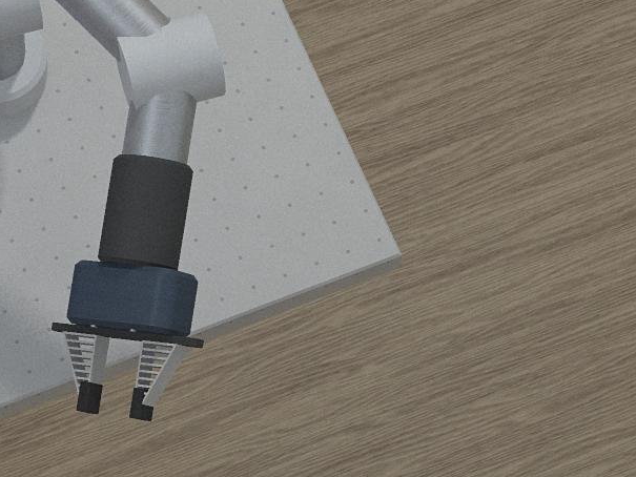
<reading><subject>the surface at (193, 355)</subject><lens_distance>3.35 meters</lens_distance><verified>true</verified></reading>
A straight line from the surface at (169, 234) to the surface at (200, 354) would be 1.2 meters long.
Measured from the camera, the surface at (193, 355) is 3.35 meters away.
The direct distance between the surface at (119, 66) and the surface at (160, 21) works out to 0.05 meters.
